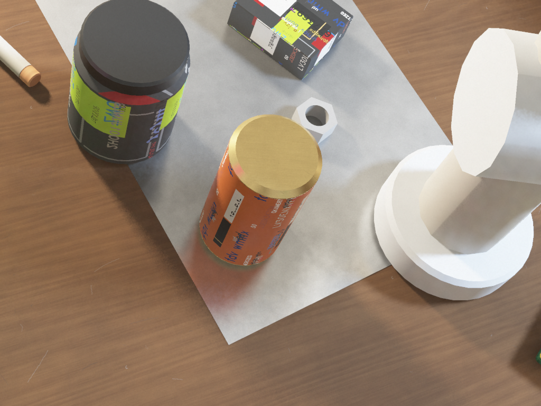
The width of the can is 6.3 centimeters.
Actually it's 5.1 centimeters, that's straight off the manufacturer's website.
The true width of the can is 5.1 centimeters.
